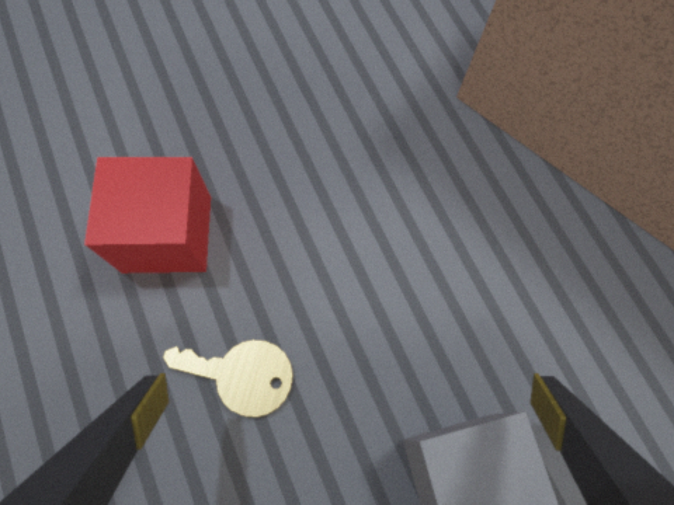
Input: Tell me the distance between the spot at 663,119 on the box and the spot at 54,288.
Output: About 207 millimetres.
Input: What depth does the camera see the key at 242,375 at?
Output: About 167 millimetres.
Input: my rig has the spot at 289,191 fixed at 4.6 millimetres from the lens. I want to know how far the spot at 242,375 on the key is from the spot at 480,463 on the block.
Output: About 79 millimetres.
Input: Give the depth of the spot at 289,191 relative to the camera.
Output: Roughly 193 millimetres. The 4.6 millimetres figure must have the wrong number or unit.
